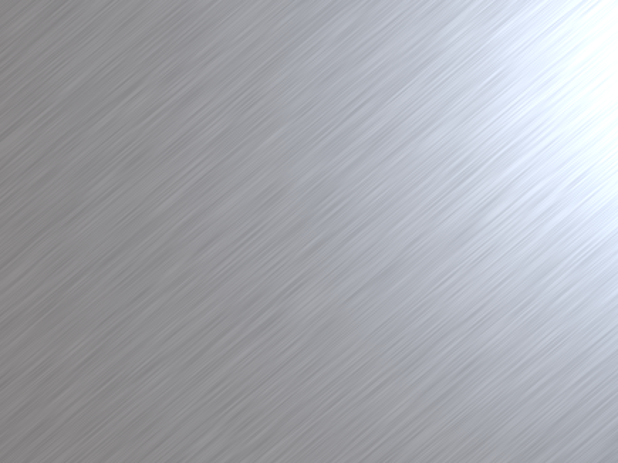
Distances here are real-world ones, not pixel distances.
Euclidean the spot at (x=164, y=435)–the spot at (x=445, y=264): 10 centimetres
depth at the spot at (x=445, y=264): 57.8 centimetres
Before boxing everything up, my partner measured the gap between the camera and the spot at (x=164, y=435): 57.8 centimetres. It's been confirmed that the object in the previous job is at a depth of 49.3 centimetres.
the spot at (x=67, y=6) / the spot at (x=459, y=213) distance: 13.5 centimetres
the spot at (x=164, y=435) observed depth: 57.8 centimetres
